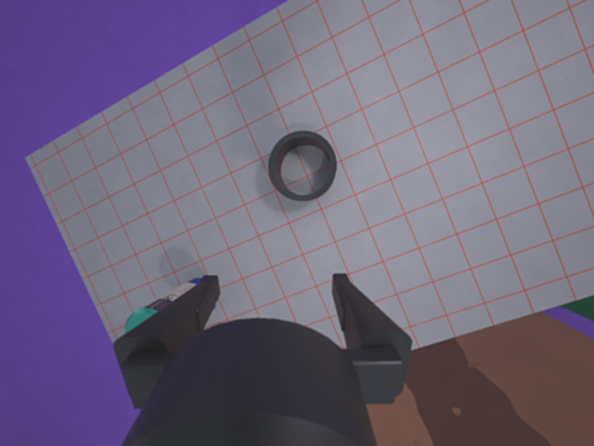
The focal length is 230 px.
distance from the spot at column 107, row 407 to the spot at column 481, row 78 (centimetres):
242
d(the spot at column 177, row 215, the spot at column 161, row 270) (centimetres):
10
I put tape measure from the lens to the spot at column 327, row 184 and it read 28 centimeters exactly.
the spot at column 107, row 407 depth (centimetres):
142
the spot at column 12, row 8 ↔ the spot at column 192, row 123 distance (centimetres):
192
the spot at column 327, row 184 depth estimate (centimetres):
28
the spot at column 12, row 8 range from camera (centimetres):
125
